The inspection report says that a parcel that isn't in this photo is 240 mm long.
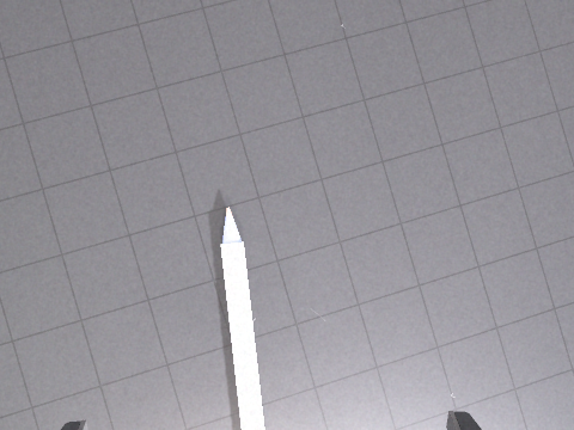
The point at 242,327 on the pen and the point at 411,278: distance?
~83 mm
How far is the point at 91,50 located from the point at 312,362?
~174 mm
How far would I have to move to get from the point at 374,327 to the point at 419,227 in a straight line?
~52 mm
